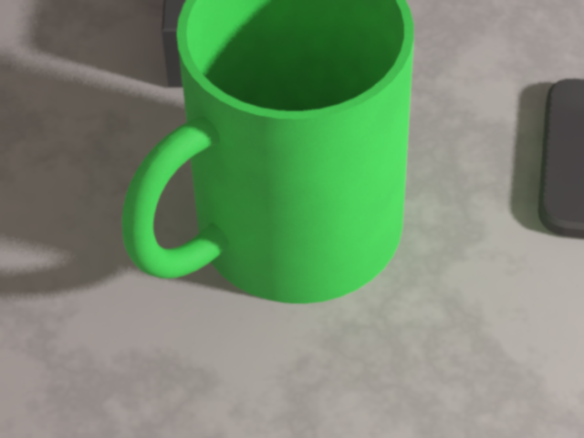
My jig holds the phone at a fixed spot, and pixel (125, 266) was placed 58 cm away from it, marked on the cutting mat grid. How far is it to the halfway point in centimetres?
29 cm
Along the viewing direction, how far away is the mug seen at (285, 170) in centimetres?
About 50.9 cm
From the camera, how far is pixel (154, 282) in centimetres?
About 57.6 cm
